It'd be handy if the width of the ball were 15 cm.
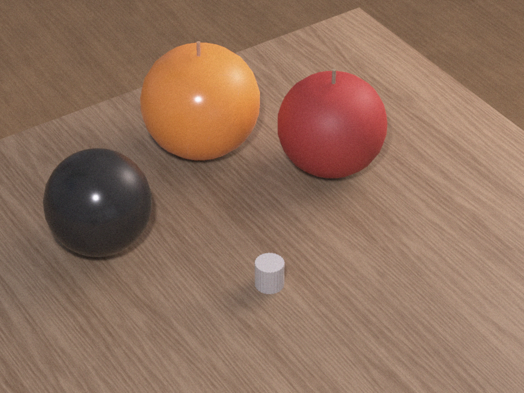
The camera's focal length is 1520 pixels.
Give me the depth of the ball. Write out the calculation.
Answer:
Actual span ≈ 6.5 cm
Opposite edges: (49, 178), (146, 226)
Span in pixels = √((146 − 49)² + (226 − 178)²) = 108 px
Distance from the camera = focal length × actual span ÷ span in pixels = 1520 × 6.5 ÷ 108 = 91.5 cm
